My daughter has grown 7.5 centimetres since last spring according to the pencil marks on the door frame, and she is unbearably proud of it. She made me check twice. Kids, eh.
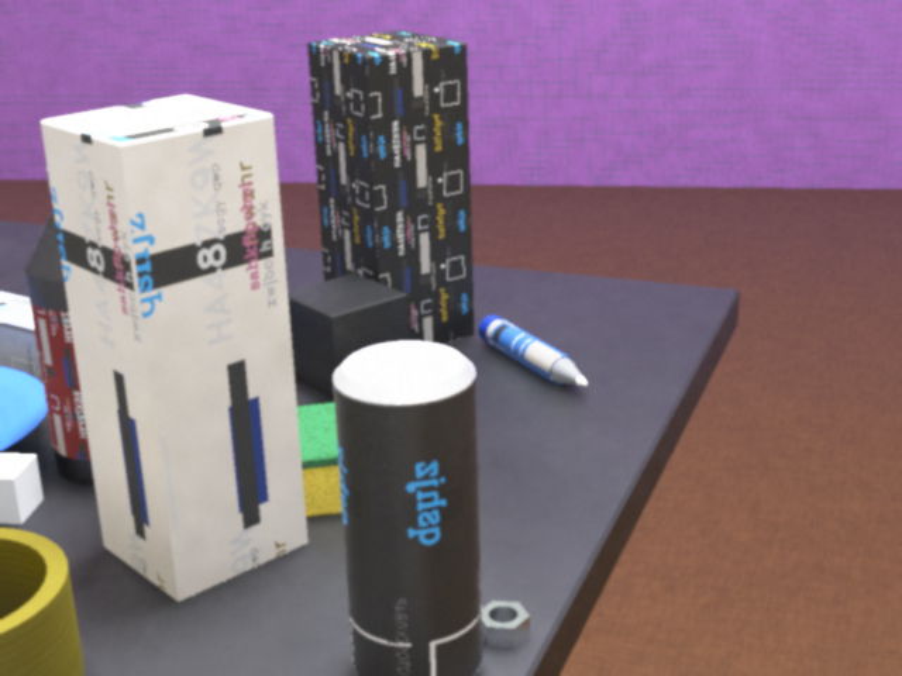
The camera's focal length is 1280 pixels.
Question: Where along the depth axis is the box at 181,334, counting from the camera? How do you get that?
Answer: Actual size ≈ 21.8 cm
Opposite edges: (154, 101), (225, 580)
Apparent size = √((225 − 154)² + (580 − 101)²) = 484 px
Distance = focal length × actual size ÷ apparent size = 1280 × 21.8 ÷ 484 = 57.7 cm
